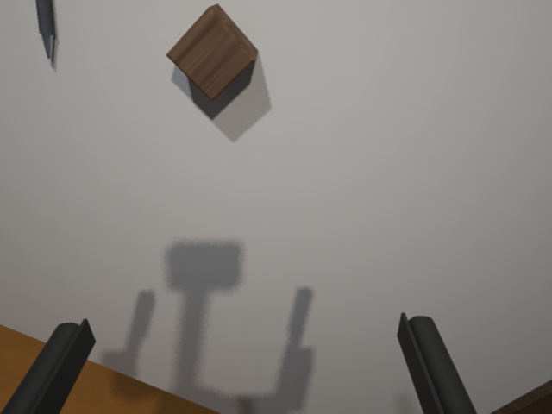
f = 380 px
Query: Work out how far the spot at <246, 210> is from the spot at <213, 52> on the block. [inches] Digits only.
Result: 4.9
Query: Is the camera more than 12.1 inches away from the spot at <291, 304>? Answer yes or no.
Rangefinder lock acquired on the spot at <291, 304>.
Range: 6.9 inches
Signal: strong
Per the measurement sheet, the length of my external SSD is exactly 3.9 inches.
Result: No
